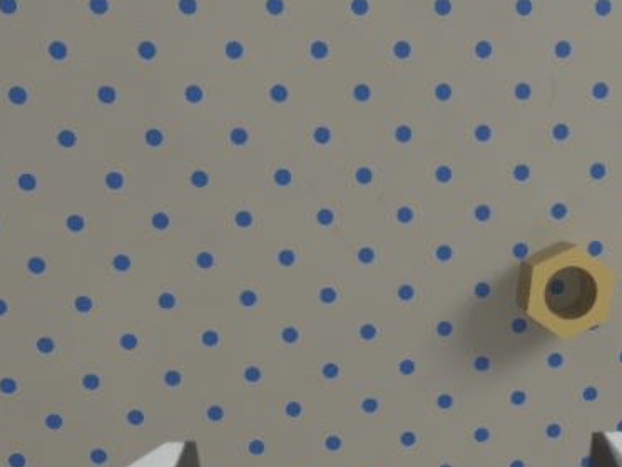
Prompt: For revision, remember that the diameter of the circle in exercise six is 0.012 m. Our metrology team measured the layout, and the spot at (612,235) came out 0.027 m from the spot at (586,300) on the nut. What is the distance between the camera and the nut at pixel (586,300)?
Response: about 0.221 m

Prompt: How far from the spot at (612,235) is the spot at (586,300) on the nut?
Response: 0.027 m

